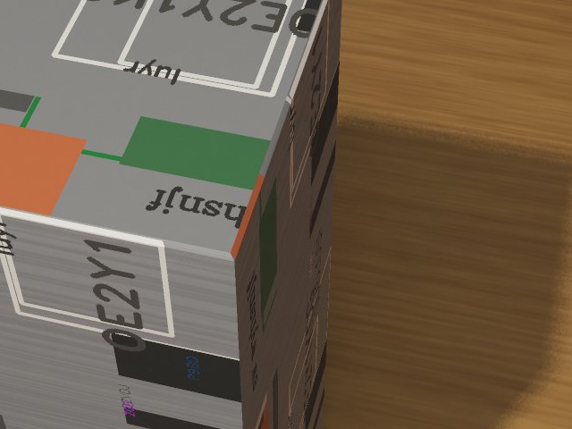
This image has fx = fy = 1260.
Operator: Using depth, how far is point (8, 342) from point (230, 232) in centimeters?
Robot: ~5.3cm
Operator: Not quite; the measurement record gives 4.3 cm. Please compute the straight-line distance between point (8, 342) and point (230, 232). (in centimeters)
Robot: 4.3cm
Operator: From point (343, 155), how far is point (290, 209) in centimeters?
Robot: ~18cm
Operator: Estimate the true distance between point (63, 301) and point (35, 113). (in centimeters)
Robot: ~2.4cm
